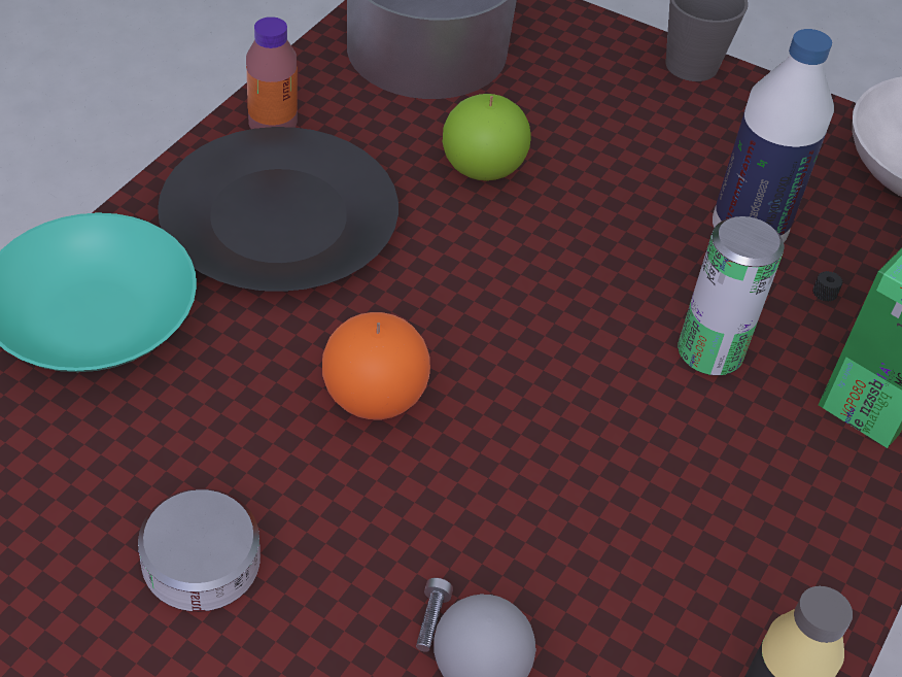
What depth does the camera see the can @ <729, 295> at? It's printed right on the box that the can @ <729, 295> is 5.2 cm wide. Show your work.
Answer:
True span = 5.2 cm (given)
Endpoints: (696, 283), (762, 308)
Span in pixels = sqrt((762 - 696)**2 + (308 - 283)**2) = 71 px
Focal length ~ 1340 px
Distance from the camera = focal length * true span / span in pixels = 1340 * 5.2 / 71 = 98.1 cm
